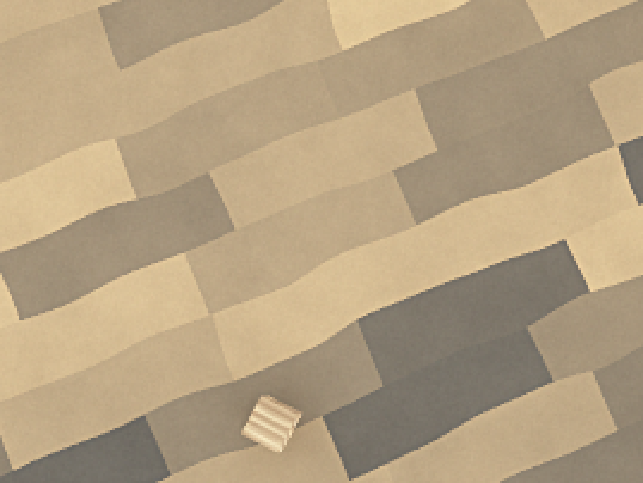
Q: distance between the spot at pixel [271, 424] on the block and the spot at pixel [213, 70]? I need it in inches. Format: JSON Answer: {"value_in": 7.7}
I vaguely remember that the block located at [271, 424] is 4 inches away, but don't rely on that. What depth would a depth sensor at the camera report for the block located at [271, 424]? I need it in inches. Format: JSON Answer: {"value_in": 16.4}
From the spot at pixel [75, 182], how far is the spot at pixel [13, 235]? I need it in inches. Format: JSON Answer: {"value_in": 1.7}
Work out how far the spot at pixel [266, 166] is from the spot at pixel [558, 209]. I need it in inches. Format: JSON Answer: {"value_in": 6.4}
